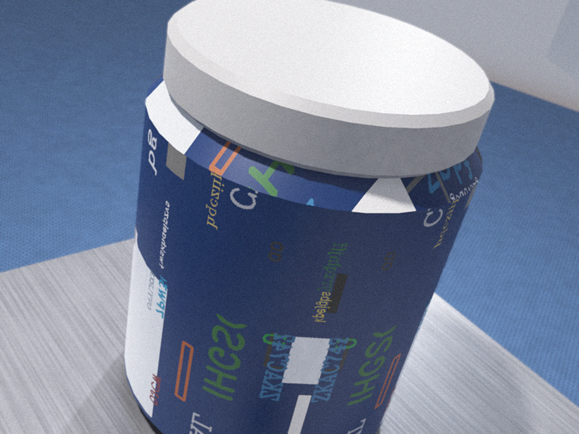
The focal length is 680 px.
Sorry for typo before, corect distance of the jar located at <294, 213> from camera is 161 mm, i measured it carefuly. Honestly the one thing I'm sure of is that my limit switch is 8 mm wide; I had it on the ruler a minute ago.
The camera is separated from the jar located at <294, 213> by 161 mm.
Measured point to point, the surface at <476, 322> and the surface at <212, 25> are 2737 mm apart.
